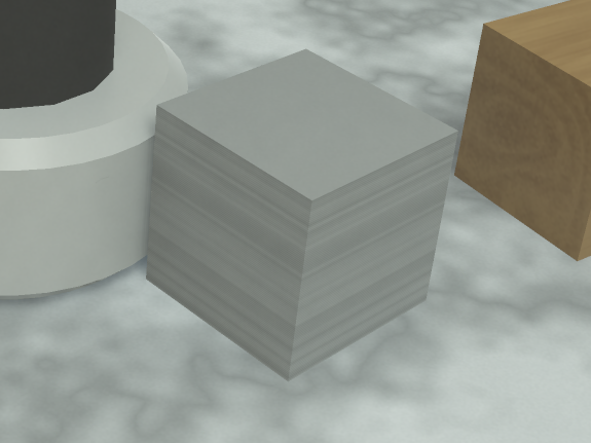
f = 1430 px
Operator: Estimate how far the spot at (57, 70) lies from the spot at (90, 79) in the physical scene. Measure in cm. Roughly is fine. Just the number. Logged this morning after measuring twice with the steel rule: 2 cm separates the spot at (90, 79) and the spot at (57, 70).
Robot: 2
